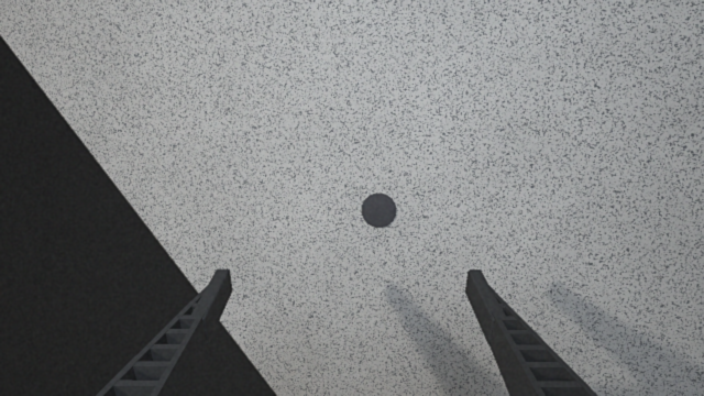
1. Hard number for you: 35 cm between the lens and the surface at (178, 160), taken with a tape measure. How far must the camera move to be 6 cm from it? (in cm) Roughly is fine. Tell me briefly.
It works out to 29 cm.
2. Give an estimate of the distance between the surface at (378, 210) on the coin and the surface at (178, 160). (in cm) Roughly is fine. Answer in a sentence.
The surface at (378, 210) on the coin and the surface at (178, 160) are 18 cm apart.
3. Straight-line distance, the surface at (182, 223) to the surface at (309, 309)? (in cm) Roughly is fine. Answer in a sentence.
A straight line from the surface at (182, 223) to the surface at (309, 309) would be 14 cm long.
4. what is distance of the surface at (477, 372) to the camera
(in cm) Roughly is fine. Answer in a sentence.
The z-distance from the camera to the surface at (477, 372) is 33 cm.
